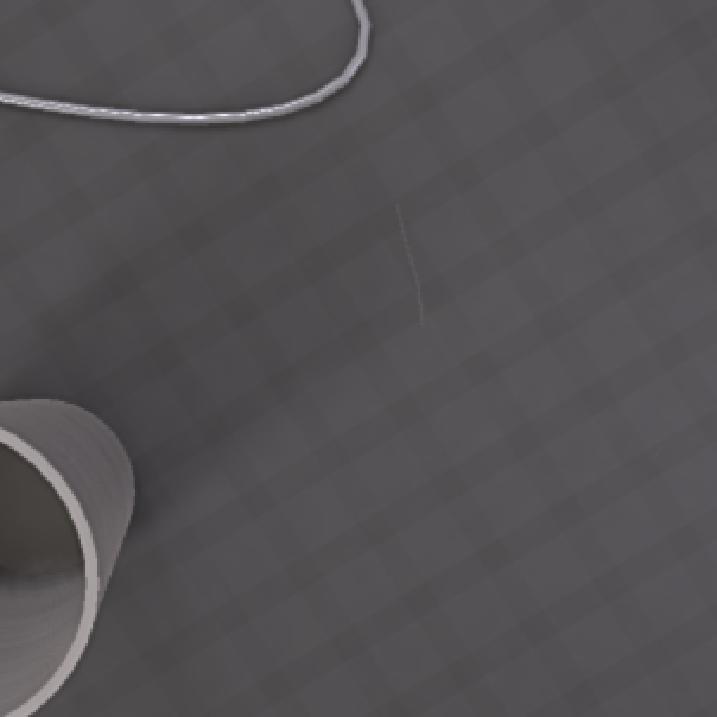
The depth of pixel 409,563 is 33 cm.
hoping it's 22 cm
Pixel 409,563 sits 33 cm from the camera.
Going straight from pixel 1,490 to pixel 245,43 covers 16.6 cm.
